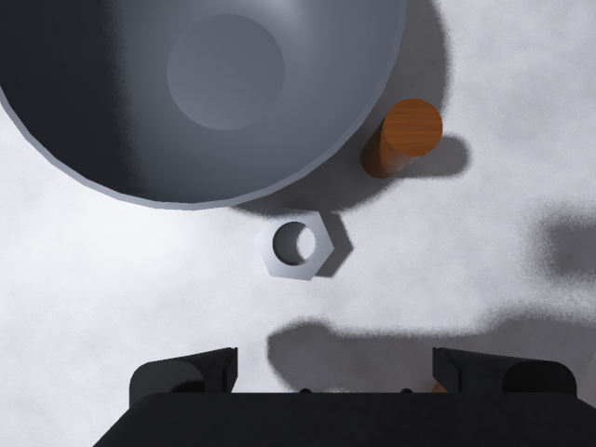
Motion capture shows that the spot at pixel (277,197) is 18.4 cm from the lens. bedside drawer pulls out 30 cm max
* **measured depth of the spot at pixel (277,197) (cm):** 18.4
